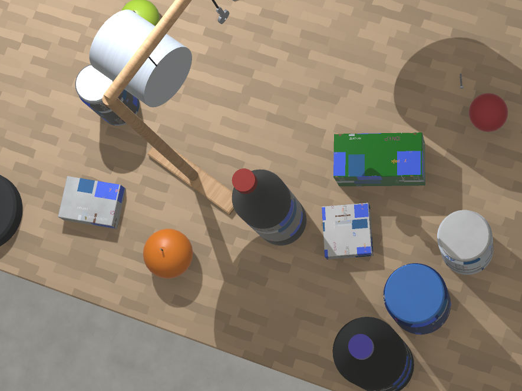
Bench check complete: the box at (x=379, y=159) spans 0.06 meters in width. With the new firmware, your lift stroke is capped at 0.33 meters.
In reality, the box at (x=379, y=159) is 0.06 meters wide.
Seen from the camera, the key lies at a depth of 1.34 meters.
